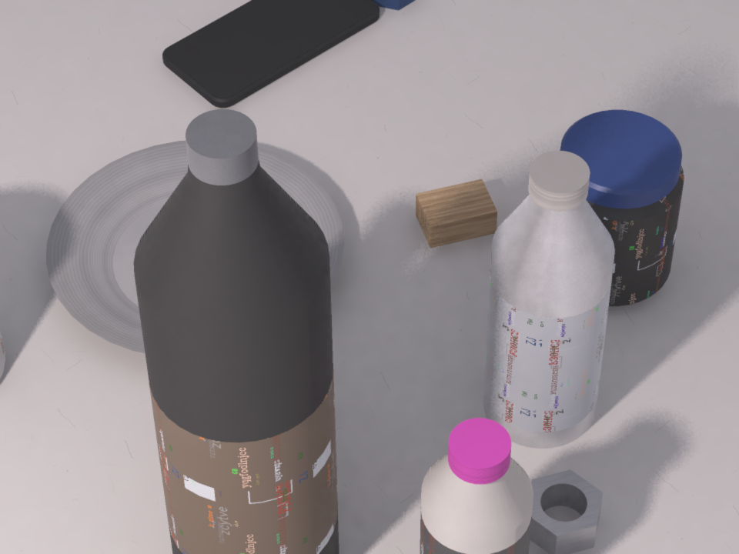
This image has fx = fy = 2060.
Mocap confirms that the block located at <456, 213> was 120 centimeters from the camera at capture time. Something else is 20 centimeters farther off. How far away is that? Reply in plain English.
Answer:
Going by the figure you gave, it's 140 centimeters.
